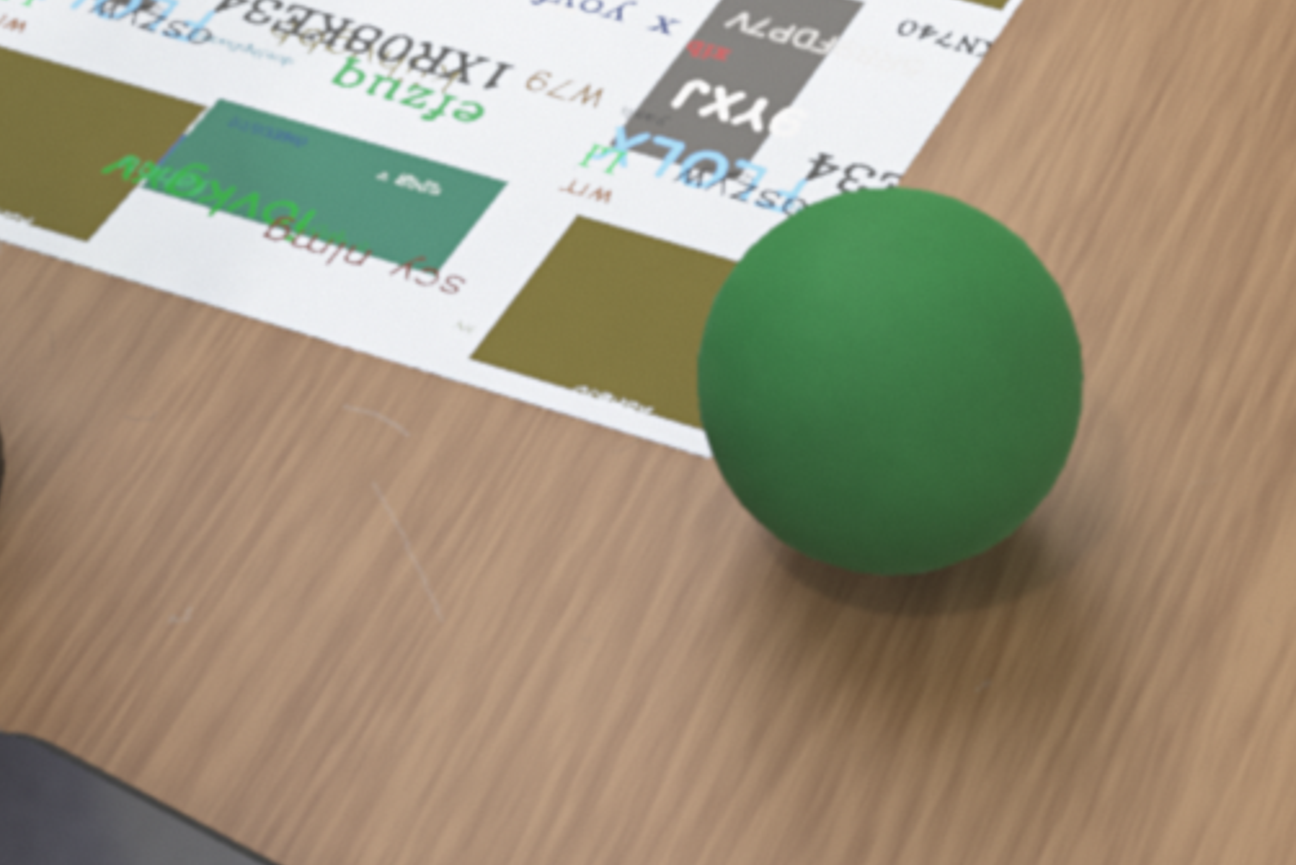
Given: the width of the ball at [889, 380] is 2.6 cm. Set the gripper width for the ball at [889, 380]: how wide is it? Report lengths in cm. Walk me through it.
Actual size ≈ 2.6 cm (your figure)
So the width is 2.6 cm.
